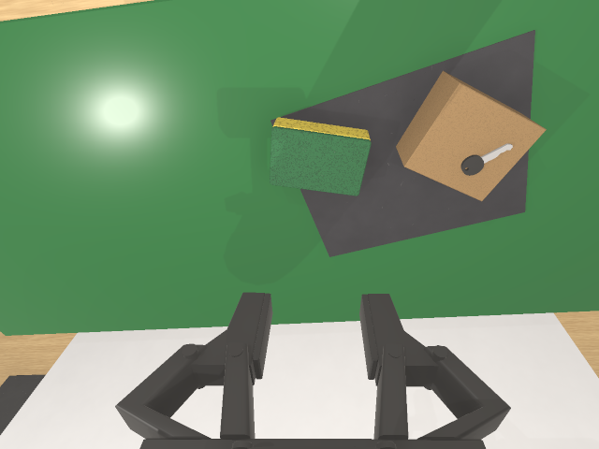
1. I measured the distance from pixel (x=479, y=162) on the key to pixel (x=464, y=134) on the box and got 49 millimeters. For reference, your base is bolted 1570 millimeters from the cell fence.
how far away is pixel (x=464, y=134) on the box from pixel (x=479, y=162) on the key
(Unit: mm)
49
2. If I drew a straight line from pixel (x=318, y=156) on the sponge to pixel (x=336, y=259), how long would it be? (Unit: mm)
270
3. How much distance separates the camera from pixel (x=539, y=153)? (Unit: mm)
489
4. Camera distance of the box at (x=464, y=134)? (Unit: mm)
405
